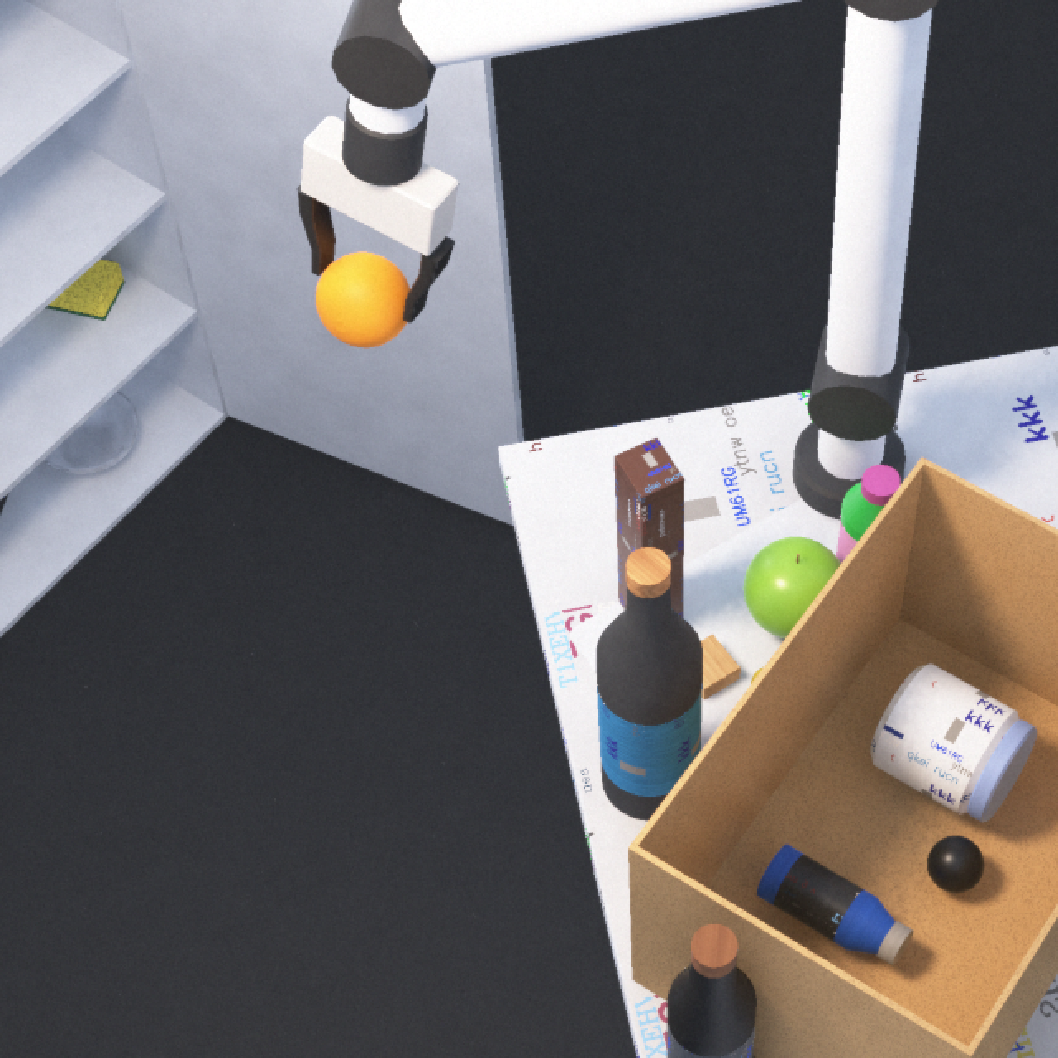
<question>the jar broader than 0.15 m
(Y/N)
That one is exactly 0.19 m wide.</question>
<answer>Y</answer>
